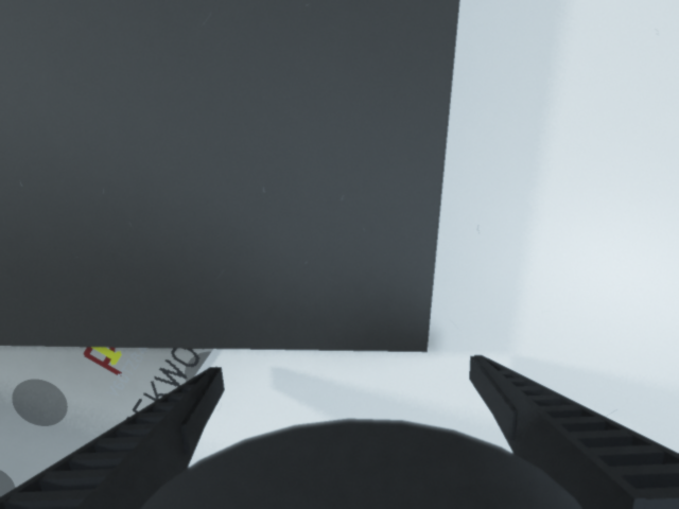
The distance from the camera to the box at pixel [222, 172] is 90 mm.
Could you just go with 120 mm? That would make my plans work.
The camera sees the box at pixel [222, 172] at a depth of 90 mm.
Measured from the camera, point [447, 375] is 132 mm away.
